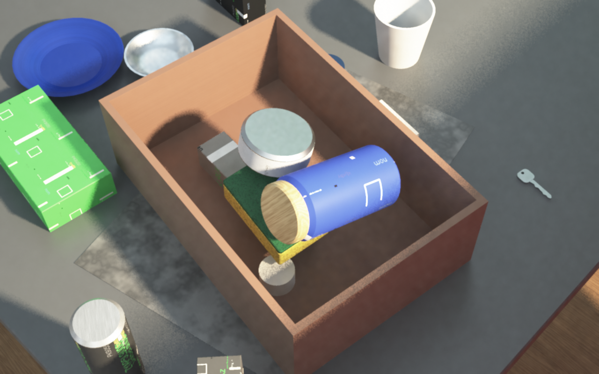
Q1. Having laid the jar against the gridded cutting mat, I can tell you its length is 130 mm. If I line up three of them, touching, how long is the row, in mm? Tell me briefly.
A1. That comes to 390 mm.

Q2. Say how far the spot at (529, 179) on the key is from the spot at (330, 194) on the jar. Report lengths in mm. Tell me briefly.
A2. It comes to 269 mm.

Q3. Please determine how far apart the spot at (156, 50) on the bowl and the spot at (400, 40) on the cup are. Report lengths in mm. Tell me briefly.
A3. It comes to 289 mm.

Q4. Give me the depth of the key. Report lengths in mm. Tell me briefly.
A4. 887 mm.

